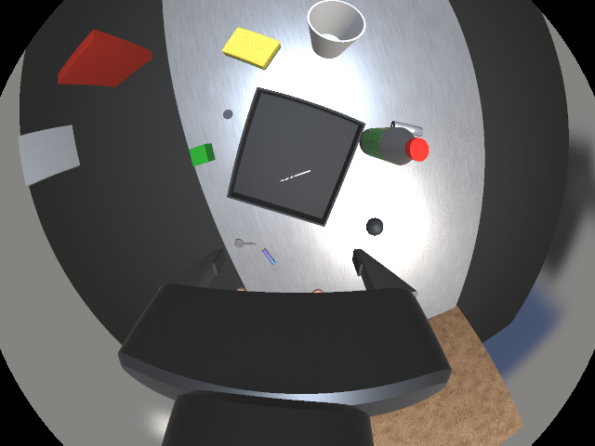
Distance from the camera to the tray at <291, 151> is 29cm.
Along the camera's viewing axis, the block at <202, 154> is 26cm out.
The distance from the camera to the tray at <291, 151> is 29cm.
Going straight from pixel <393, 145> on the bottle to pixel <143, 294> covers 203cm.
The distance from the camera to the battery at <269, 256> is 36cm.
